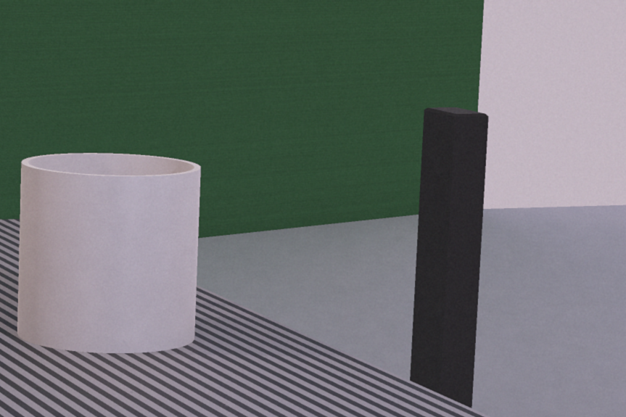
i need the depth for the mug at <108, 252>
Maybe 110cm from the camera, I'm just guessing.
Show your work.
Physical size ~ 8.2 cm
Opposite edges: (19, 251), (196, 255)
Size in pixels = sqrt((196 - 19)**2 + (255 - 251)**2) = 177 px
Focal length ~ 2300 px
Depth = focal length * physical size / size in pixels = 2300 * 8.2 / 177 = 106.6 cm
